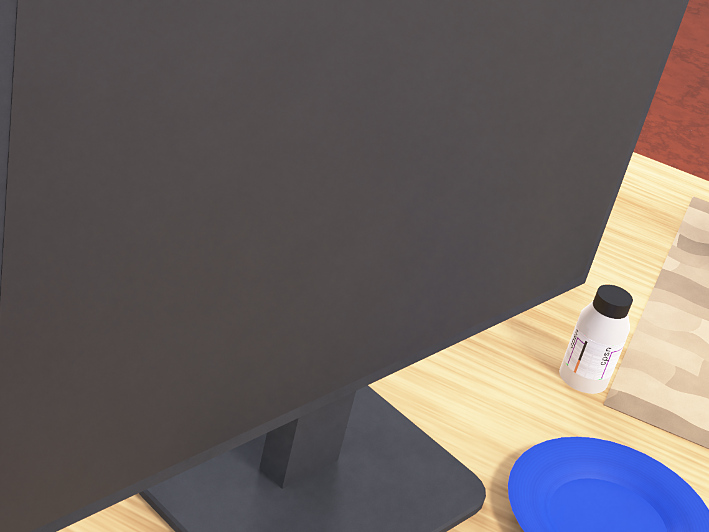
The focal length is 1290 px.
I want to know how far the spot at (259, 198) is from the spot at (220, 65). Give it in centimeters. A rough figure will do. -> 10
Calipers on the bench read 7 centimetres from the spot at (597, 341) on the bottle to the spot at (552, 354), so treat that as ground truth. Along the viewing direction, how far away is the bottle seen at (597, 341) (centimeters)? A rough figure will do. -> 102
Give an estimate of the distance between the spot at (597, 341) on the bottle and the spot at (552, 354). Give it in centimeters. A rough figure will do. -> 7
